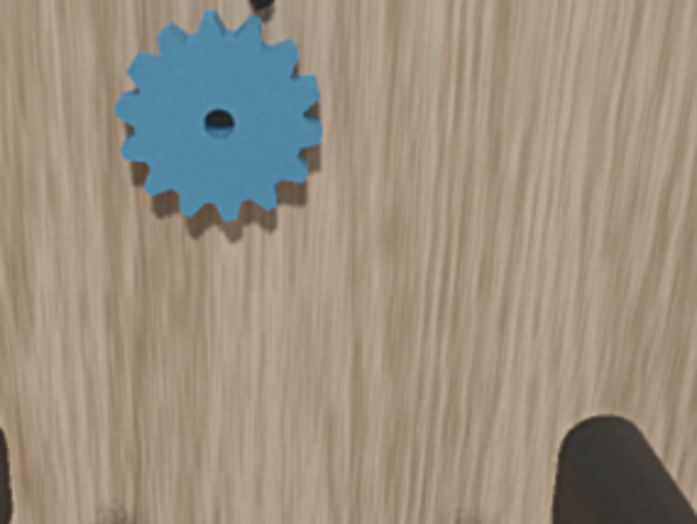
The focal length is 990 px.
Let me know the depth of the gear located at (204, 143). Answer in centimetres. Close to 19.3cm.
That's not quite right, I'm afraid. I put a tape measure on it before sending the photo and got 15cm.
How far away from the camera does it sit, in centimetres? It's 15cm away.
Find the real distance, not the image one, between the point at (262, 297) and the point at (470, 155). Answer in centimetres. 4.2cm
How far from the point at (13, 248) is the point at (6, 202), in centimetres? Straight line: 0.8cm.
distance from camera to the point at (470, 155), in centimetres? That's 16.2cm.
